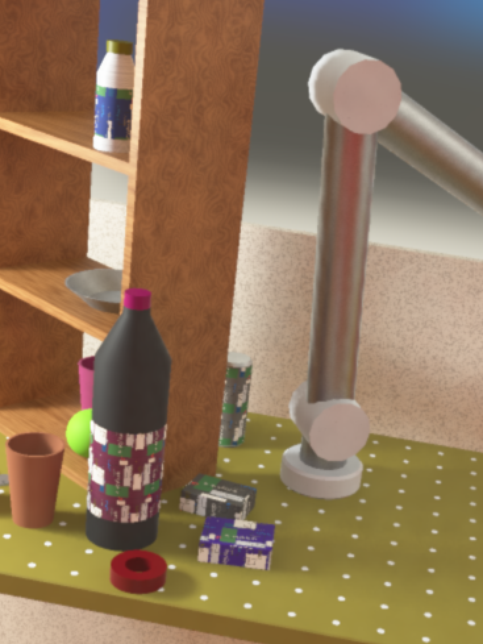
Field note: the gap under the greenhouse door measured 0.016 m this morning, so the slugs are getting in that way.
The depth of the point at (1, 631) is 2.14 m.
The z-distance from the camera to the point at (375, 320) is 1.8 m.
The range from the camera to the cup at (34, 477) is 1.31 m.
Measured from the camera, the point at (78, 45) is 1.55 m away.
